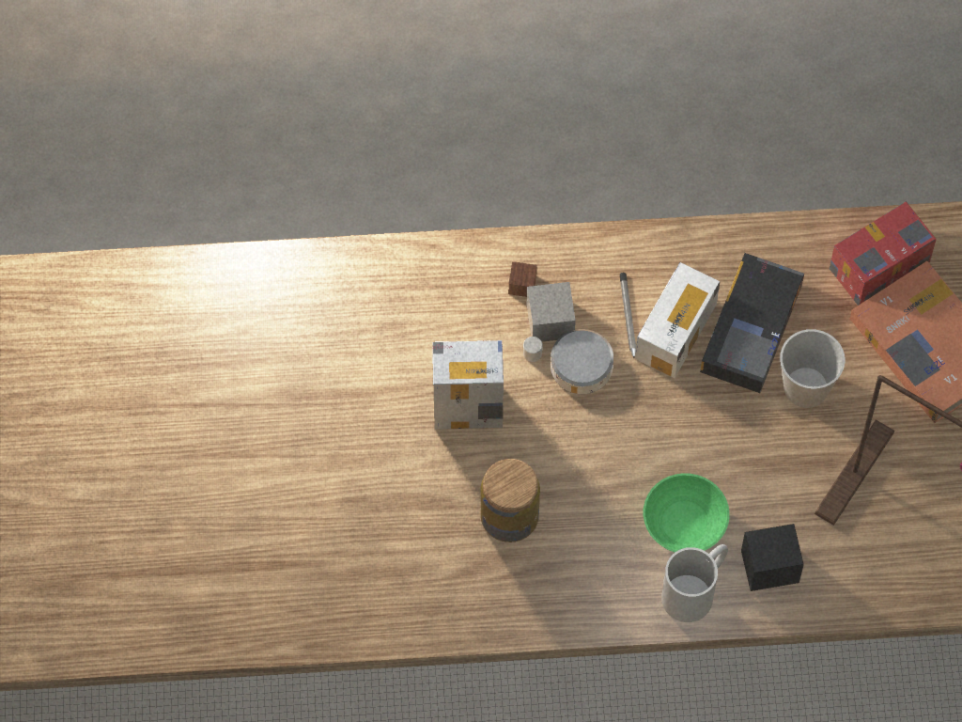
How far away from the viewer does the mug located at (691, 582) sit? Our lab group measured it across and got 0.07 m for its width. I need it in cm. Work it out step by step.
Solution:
Physical size = 7.0 cm (given)
Edge pixels: (665, 572), (715, 587)
Apparent size = sqrt((715 - 665)^2 + (587 - 572)^2) = 52 px
Focal length: about 3410 px
Depth = focal length * physical size / apparent size = 3410 * 7.0 / 52 = 459.0 cm
